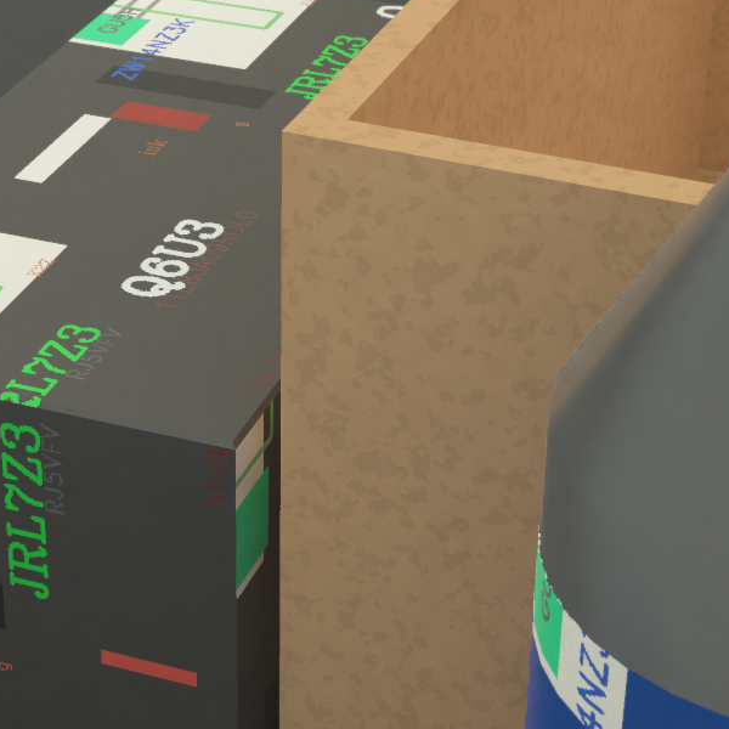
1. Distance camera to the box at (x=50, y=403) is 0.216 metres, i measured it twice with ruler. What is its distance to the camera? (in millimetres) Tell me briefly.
Along the camera's viewing axis, the box at (x=50, y=403) is 216 mm out.
